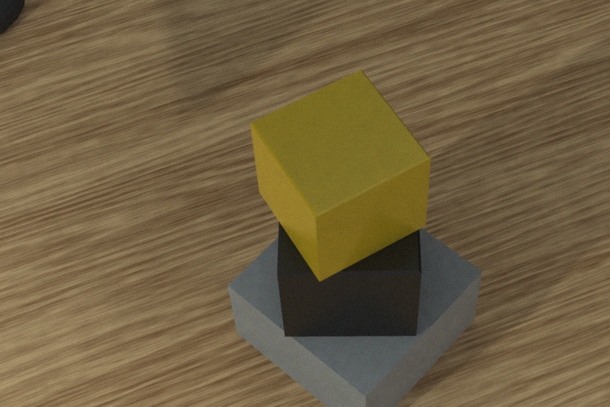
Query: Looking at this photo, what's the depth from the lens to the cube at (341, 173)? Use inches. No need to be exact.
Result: 13 inches
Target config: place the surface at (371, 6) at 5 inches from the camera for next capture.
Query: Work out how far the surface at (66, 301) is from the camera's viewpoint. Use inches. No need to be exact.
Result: 18 inches
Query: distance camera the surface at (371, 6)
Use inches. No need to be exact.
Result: 20 inches
